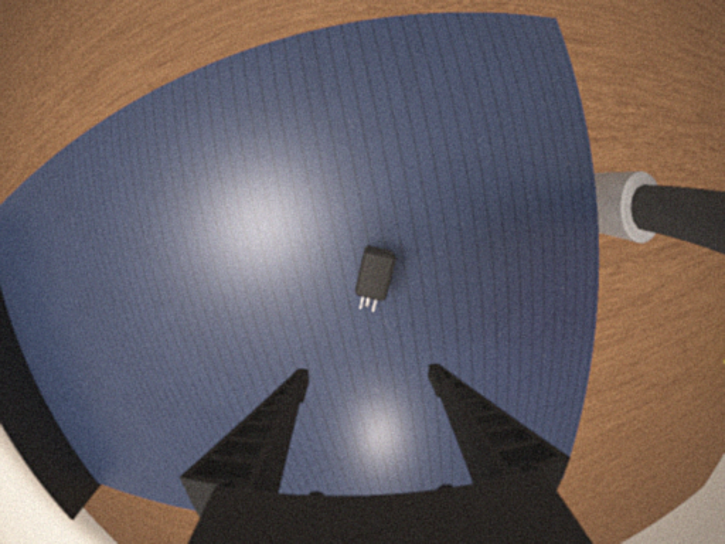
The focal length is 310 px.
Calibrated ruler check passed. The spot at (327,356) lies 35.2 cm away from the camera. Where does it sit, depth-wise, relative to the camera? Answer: 35.2 cm
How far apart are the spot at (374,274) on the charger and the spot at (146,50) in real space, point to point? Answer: 169.4 cm
